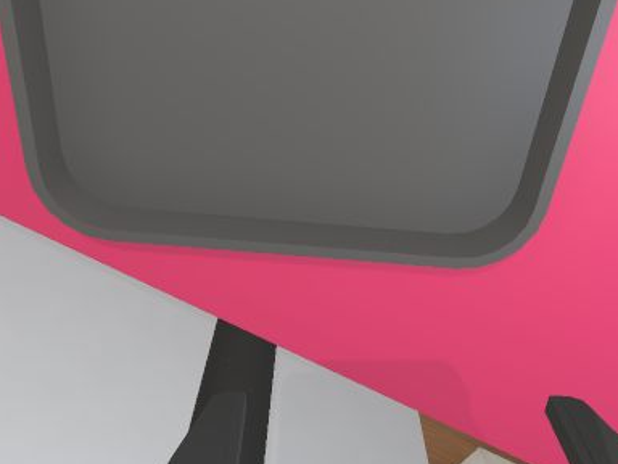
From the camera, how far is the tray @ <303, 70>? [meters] 0.308 meters
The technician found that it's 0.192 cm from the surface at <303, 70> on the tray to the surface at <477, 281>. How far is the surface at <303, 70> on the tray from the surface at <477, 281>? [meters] 0.192 cm can't be right. It looks like about 0.192 meters.
